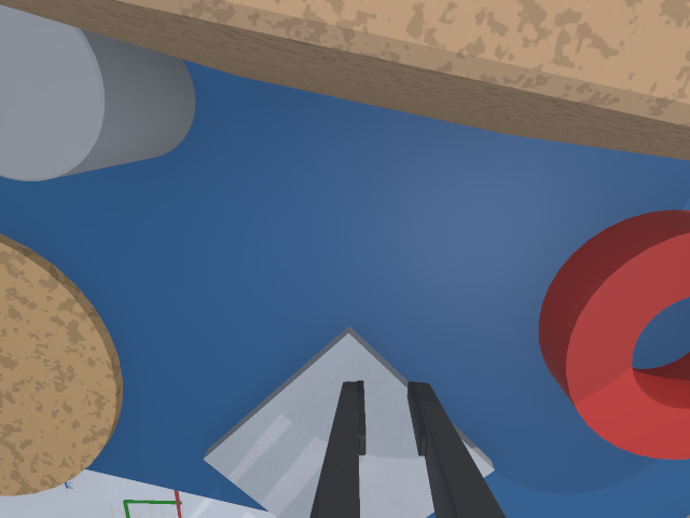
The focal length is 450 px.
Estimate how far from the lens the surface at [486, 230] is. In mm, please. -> 123 millimeters.
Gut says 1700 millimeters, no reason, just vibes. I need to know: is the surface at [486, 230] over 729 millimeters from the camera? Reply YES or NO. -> NO.
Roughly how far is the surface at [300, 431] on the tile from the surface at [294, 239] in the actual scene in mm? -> 61 millimeters.
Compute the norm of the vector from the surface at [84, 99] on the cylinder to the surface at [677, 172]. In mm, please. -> 136 millimeters.
